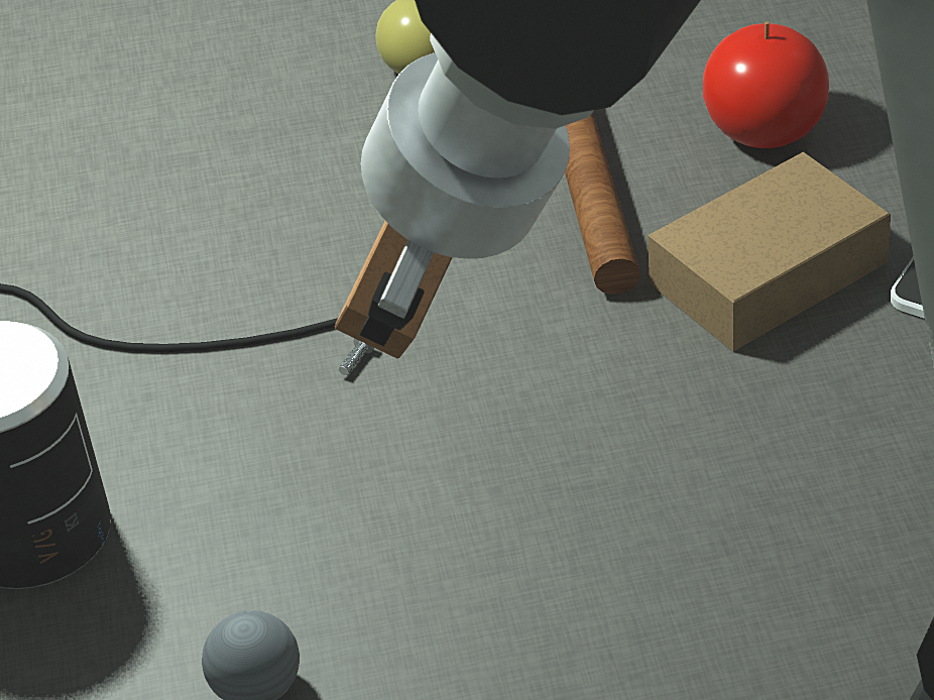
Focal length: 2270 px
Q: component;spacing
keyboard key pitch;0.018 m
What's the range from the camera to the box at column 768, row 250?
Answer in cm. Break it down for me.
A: Physical size ≈ 11.6 cm
Endpoints: (673, 303), (861, 194)
Apparent size = √((861 − 673)² + (303 − 194)²) = 217 px
Distance = focal length × physical size ÷ apparent size = 2270 × 11.6 ÷ 217 = 121.3 cm
